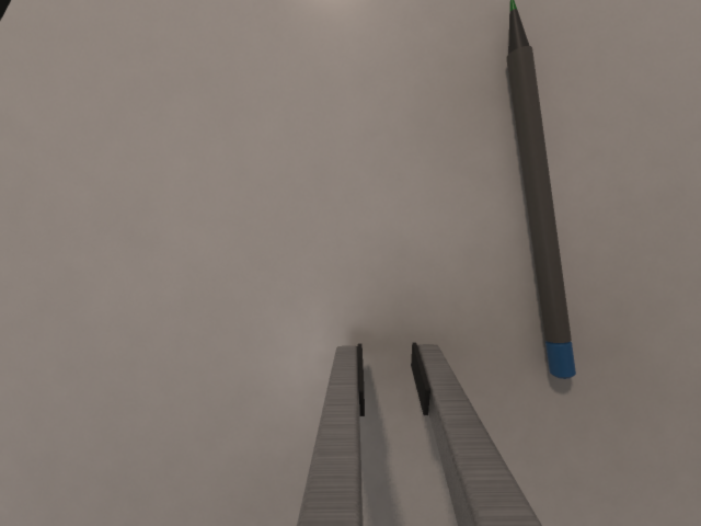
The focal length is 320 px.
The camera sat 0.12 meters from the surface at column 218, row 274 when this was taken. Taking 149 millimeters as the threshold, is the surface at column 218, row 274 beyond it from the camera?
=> no
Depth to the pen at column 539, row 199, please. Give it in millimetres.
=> 98
